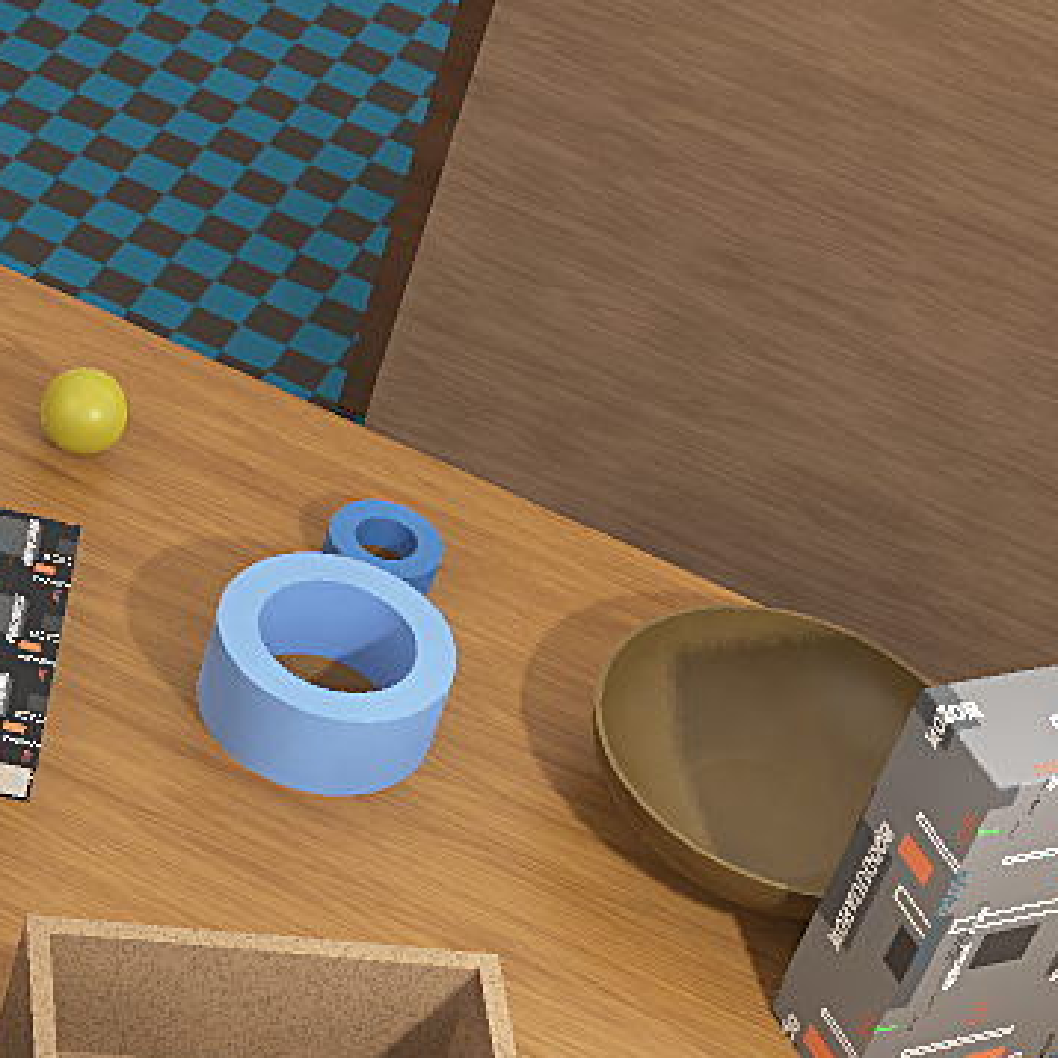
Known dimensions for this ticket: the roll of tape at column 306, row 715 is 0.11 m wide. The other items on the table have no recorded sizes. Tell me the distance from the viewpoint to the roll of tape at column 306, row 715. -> 1.64 m
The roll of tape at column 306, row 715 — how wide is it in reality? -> 0.11 m
